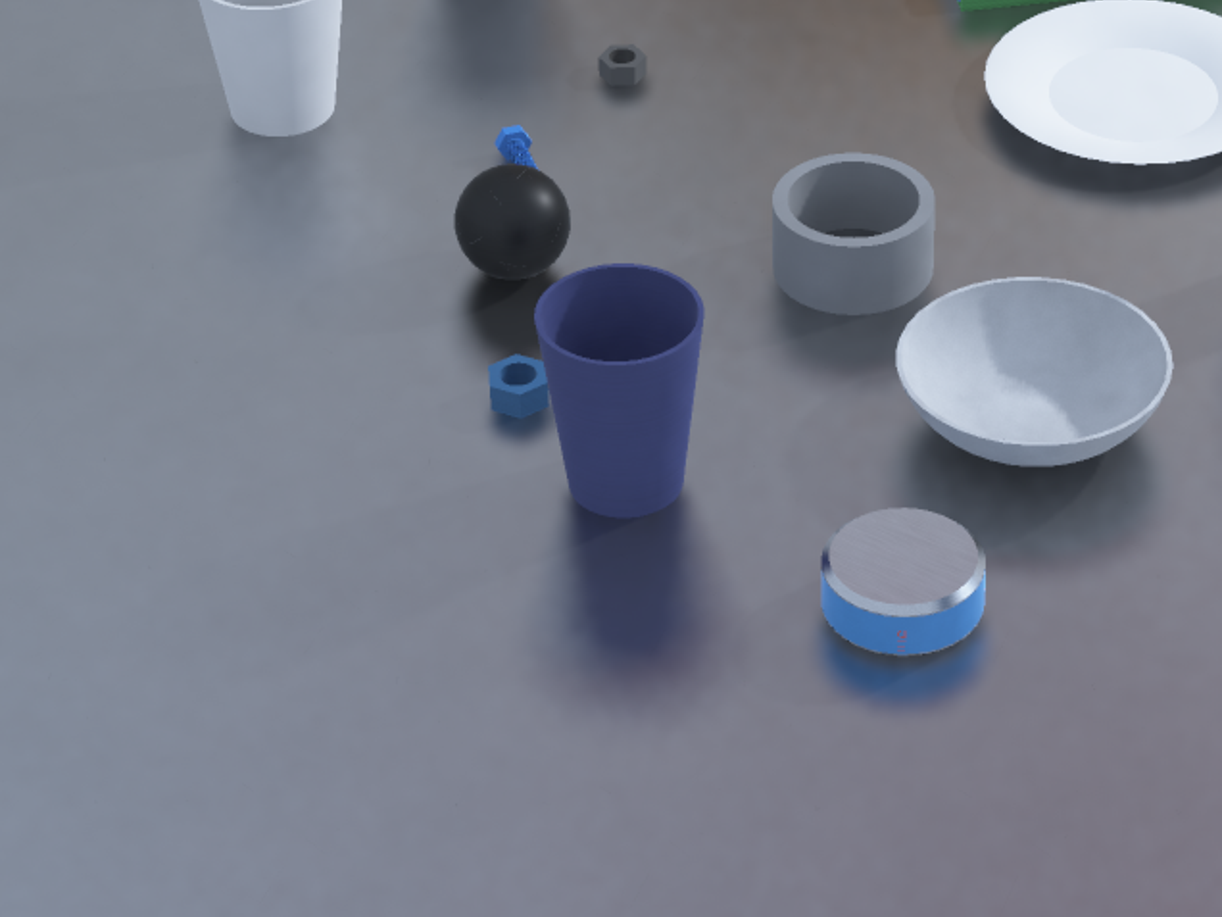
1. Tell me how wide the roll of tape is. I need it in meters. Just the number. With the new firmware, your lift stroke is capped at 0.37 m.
0.09
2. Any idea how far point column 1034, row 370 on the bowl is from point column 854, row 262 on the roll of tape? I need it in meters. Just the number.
0.12
